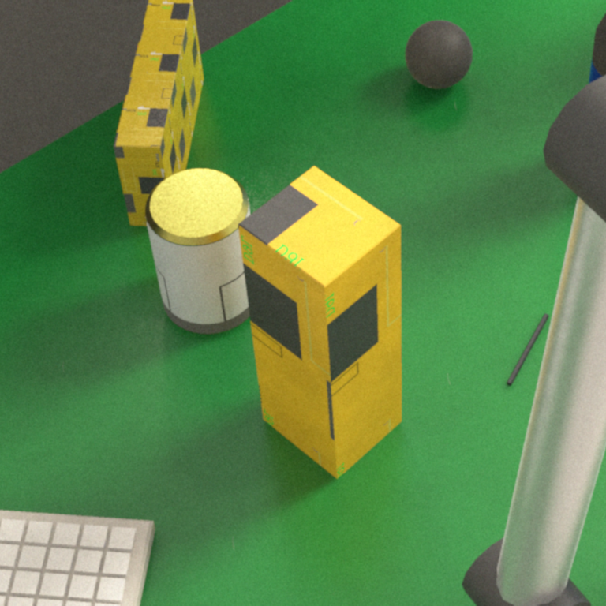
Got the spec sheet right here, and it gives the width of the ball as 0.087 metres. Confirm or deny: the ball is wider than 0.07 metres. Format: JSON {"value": true}
